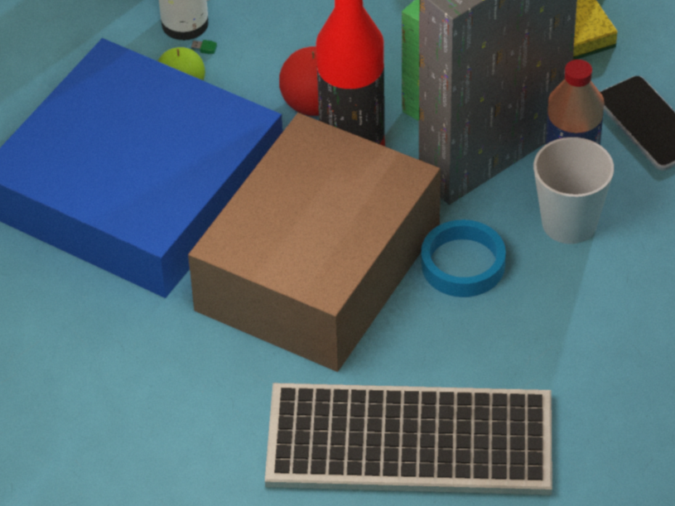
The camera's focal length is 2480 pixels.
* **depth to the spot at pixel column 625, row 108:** 295 cm.
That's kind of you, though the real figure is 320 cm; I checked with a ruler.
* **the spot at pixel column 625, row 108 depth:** 320 cm.
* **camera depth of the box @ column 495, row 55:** 297 cm.
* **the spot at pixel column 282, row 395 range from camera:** 290 cm.
